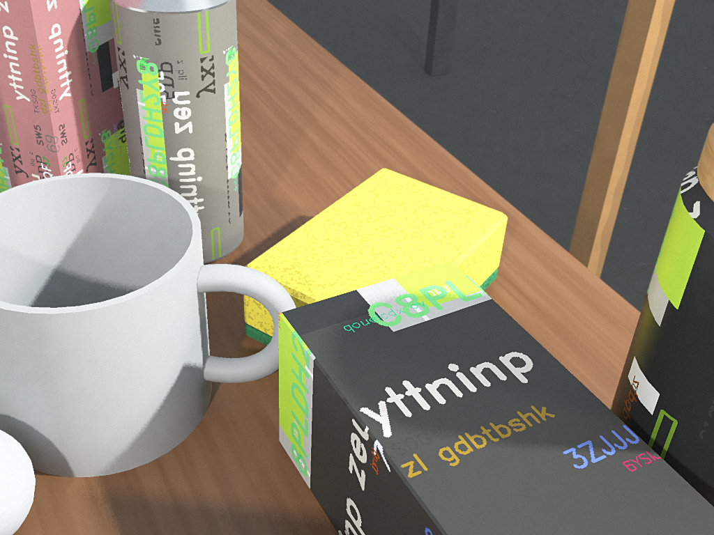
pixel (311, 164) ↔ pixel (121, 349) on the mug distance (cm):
24.7
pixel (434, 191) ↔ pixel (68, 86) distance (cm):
17.5
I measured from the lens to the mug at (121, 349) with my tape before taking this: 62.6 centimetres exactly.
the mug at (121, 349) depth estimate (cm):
62.6
